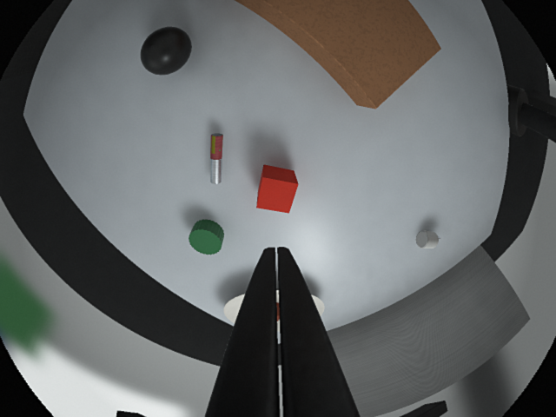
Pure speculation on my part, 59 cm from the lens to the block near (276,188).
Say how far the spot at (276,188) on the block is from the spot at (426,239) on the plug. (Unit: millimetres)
227 mm
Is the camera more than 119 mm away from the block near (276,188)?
Yes
